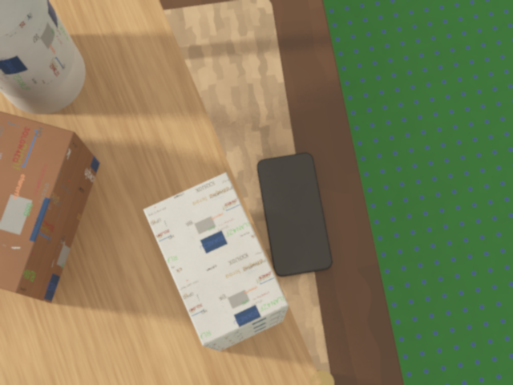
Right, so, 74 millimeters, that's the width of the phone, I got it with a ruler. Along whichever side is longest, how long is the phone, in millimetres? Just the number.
155
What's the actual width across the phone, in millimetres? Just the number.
74
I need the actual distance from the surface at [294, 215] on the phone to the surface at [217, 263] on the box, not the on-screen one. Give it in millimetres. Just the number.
500
